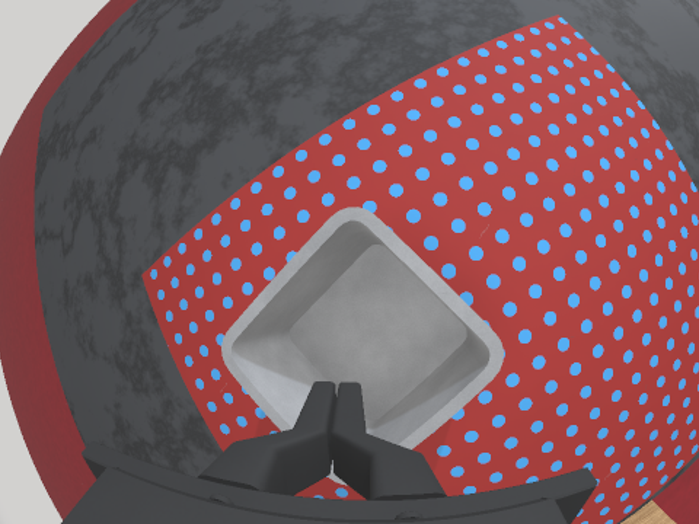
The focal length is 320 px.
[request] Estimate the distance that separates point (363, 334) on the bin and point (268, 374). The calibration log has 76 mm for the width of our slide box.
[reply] Looks like 71 mm.
